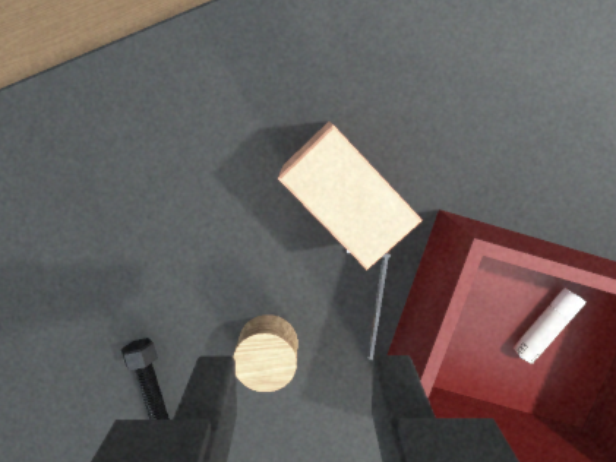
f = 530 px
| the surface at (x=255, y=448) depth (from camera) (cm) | 36.3 |
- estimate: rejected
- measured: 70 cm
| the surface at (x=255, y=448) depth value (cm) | 70 |
